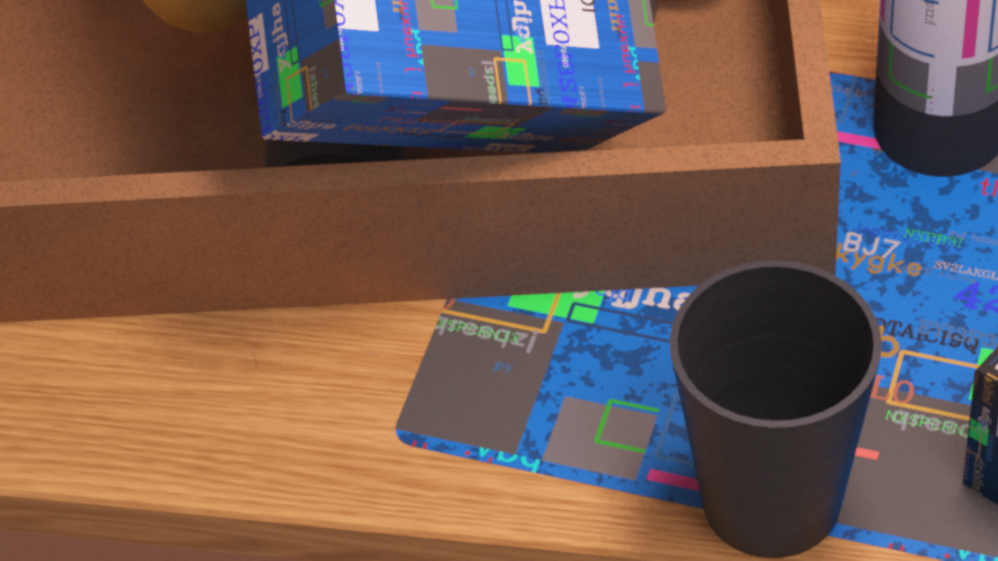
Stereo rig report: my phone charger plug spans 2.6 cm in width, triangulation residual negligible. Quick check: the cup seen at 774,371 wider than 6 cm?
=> yes
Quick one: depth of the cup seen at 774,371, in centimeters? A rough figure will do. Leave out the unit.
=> 116
